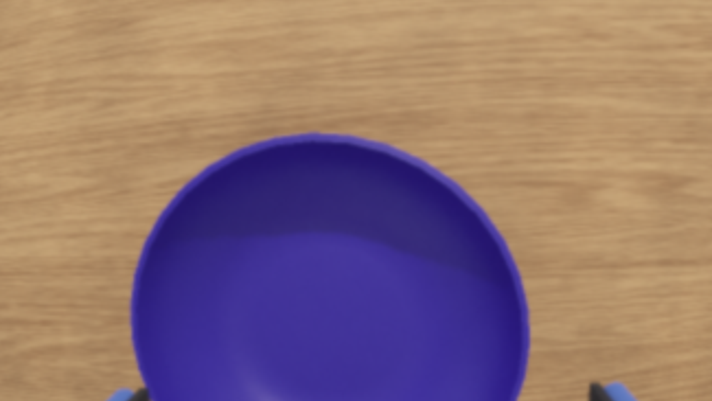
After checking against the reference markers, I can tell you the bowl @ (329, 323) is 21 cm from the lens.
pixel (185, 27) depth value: 21 cm
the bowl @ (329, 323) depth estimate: 21 cm
